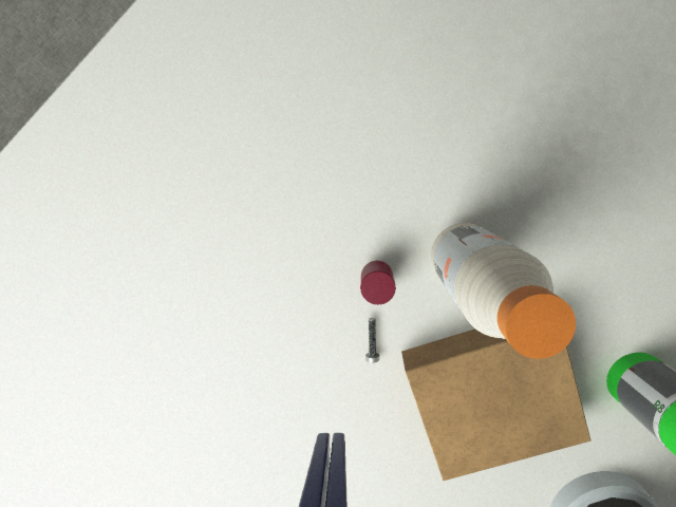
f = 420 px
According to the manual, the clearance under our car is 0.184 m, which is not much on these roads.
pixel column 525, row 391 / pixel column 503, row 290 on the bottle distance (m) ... 0.152
